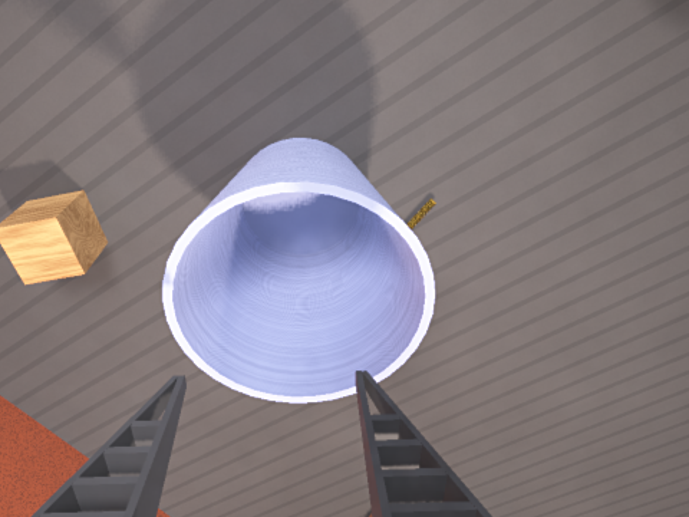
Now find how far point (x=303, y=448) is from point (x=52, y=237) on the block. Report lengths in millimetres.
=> About 207 mm.
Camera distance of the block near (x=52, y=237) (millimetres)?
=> About 192 mm.
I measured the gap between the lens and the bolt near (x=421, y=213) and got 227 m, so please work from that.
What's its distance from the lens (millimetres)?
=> It looks closer to 227 mm, so I'd double-check that 227 m.
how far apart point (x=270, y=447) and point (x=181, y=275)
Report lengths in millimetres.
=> About 202 mm.
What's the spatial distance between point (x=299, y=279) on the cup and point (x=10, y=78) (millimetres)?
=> About 149 mm.
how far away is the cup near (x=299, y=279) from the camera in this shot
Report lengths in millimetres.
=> About 220 mm.
